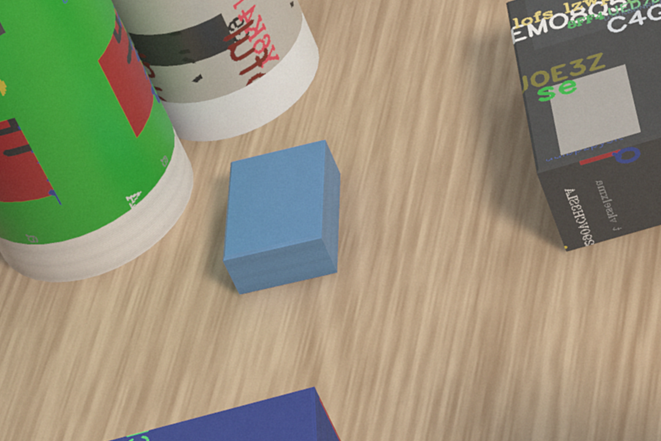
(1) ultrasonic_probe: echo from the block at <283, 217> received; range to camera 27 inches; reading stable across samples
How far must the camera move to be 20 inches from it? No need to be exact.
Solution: 7 inches
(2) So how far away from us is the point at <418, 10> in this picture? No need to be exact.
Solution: 30 inches
